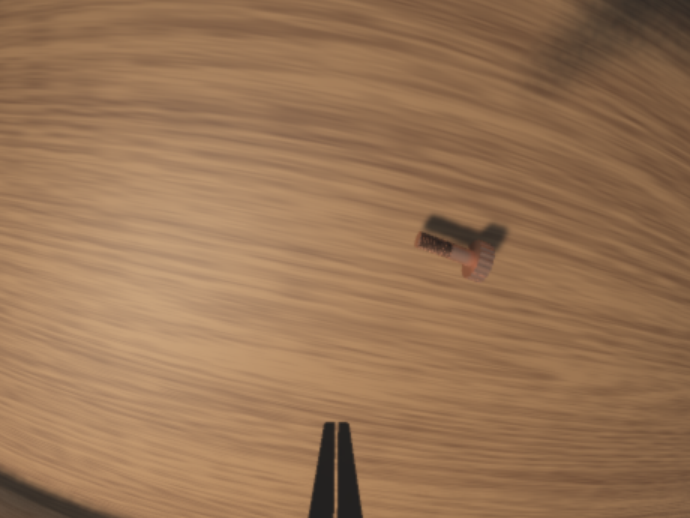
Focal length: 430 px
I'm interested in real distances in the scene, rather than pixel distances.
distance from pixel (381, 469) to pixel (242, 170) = 13.1 inches
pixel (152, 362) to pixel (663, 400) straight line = 21.3 inches
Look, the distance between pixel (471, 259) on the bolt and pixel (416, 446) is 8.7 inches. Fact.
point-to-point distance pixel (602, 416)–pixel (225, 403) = 15.4 inches
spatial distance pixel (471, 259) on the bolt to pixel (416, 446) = 8.7 inches
